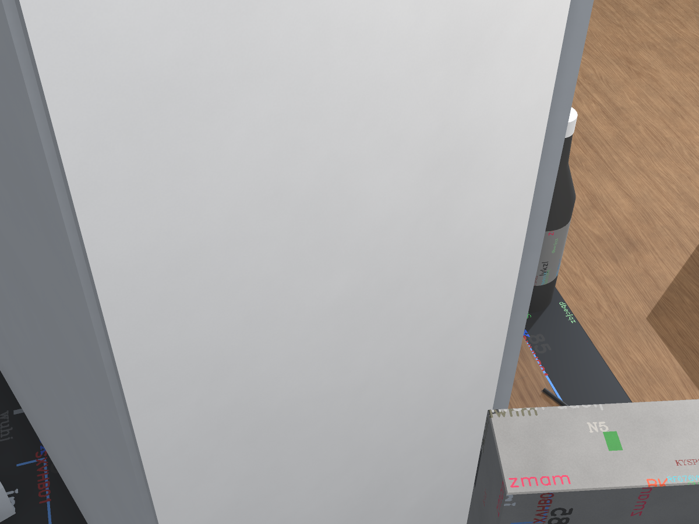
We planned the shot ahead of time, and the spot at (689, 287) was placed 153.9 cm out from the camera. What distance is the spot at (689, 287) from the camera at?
Using the given value, 153.9 cm.
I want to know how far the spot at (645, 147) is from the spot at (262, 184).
Straight line: 166.2 cm.
